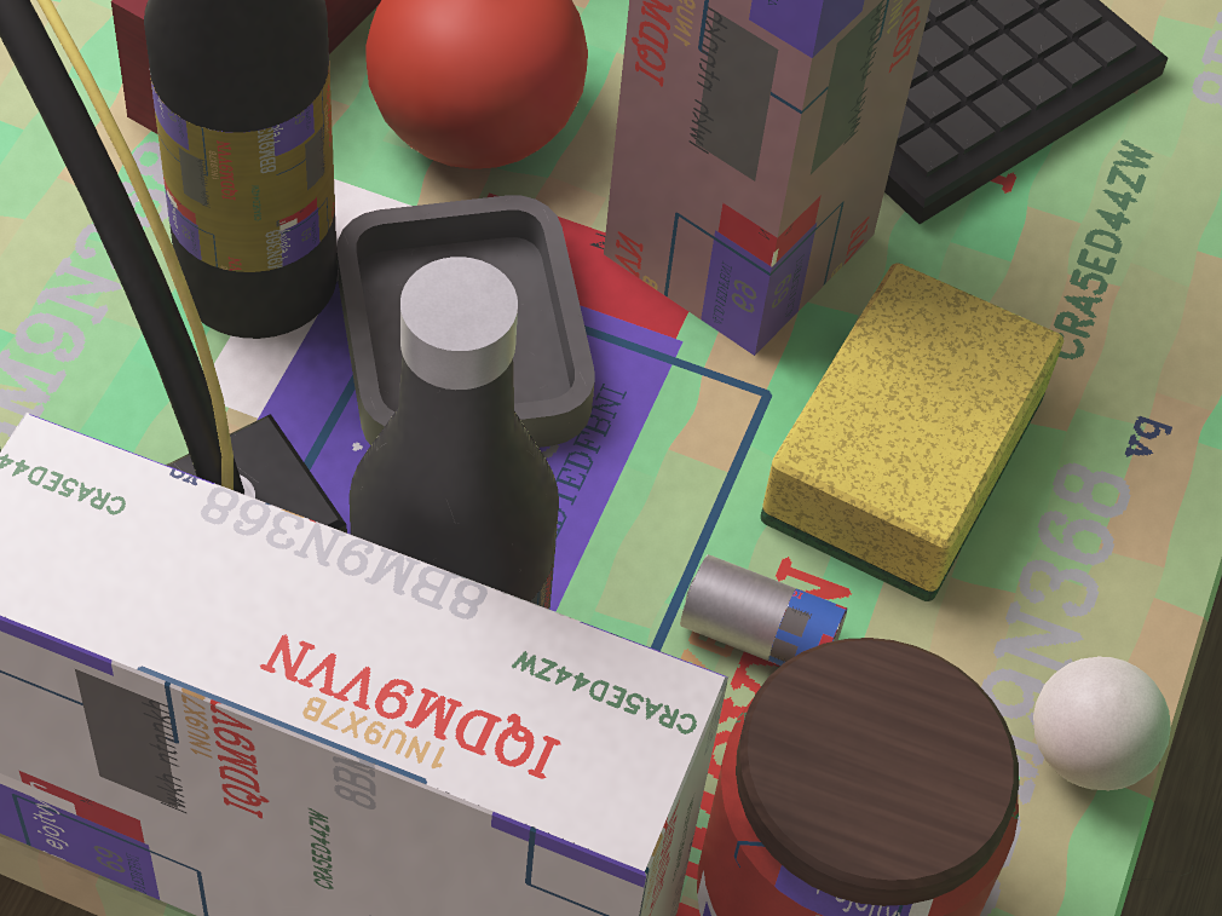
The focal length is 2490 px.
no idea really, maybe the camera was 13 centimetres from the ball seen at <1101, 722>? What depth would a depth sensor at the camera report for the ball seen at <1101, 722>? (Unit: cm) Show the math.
Real size ~ 4.2 cm
Edge pixels: (1033, 723), (1169, 723)
Size in pixels = 1169 - 1033 = 136 px
Distance = focal length * real size / size in pixels = 2490 * 4.2 / 136 = 76.9 cm
